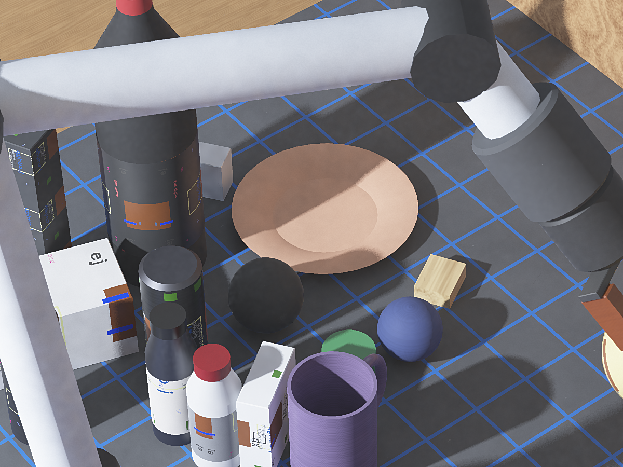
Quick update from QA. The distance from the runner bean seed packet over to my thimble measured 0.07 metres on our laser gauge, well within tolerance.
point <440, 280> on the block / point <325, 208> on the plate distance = 0.15 metres
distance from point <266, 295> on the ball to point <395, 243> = 0.16 metres
